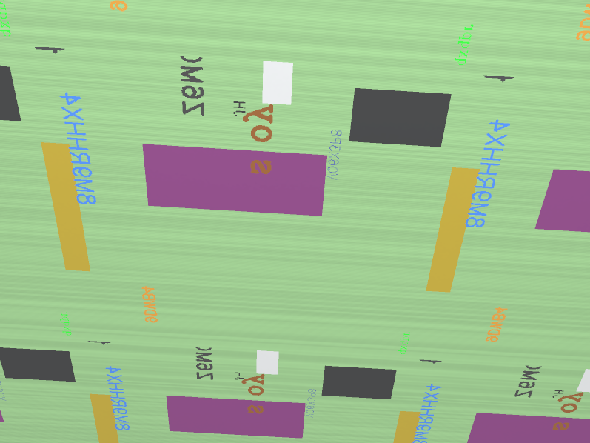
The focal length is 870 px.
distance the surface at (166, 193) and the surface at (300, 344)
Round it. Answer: 6 cm
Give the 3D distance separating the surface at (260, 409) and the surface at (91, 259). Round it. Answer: 7 cm
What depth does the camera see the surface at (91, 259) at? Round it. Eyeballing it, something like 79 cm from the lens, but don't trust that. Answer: 20 cm
